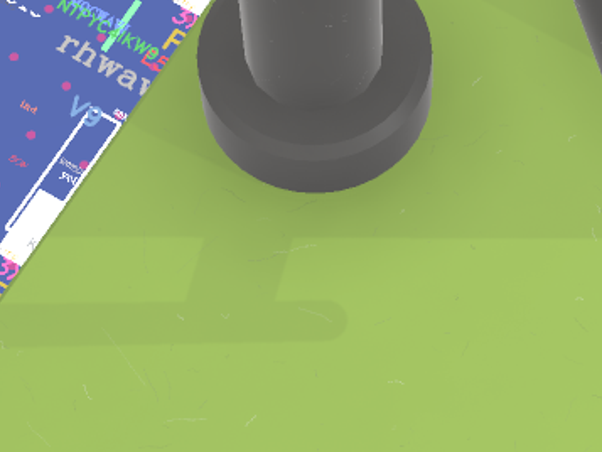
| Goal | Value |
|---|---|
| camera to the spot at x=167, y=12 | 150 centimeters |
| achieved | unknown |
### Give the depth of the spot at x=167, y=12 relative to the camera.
About 192.3 centimeters.

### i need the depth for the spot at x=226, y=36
About 118.9 centimeters.

